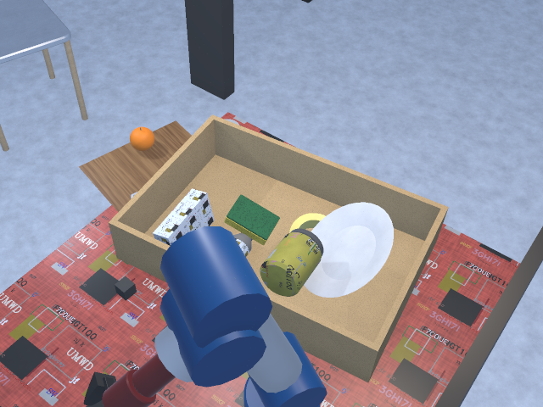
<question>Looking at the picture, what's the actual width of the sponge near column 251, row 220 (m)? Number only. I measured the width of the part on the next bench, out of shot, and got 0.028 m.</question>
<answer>0.1</answer>
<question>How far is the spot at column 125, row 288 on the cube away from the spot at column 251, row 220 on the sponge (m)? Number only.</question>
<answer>0.3</answer>
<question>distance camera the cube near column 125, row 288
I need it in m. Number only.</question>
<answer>1.33</answer>
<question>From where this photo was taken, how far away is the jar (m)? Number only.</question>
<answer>1.22</answer>
